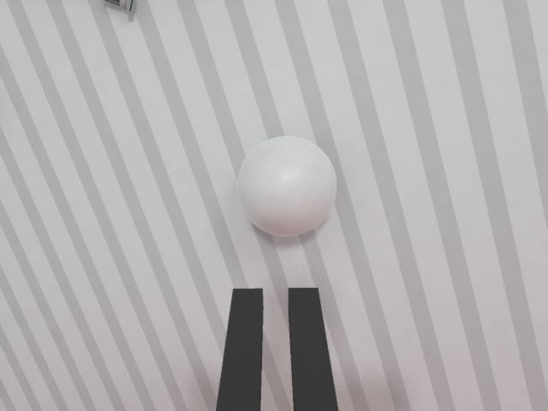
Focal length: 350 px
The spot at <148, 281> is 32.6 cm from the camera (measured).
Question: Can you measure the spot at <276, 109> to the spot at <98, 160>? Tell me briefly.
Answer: Straight line: 16.3 cm.

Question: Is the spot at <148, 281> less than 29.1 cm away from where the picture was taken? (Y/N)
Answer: N

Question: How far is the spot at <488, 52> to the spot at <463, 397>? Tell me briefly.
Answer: I get 27 cm.

